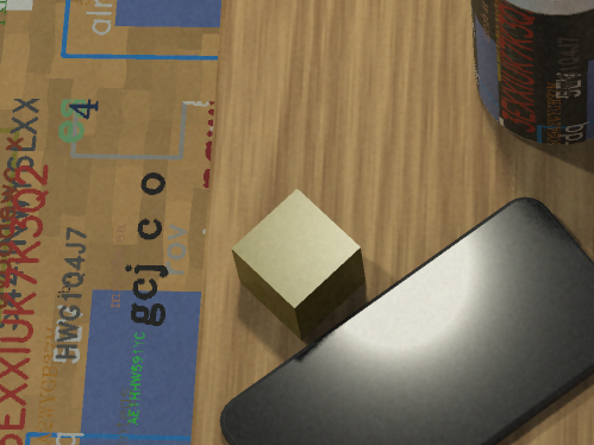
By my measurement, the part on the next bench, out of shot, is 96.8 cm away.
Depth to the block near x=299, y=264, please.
Its depth is about 115.3 cm.
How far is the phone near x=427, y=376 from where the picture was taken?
Approximately 116 cm.
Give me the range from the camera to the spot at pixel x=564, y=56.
It's roughly 112.4 cm from the lens.
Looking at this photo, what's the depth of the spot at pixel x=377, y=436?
Looks like 115.2 cm.
